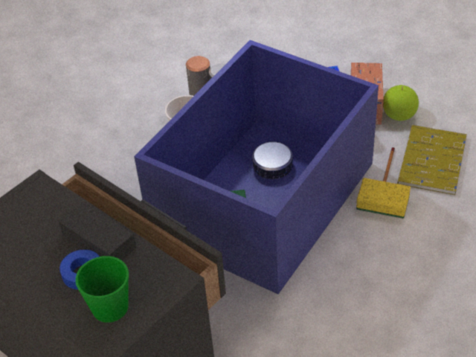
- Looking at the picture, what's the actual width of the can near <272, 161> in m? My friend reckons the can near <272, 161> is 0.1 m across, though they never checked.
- 0.08 m
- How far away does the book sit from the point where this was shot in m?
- 1.91 m
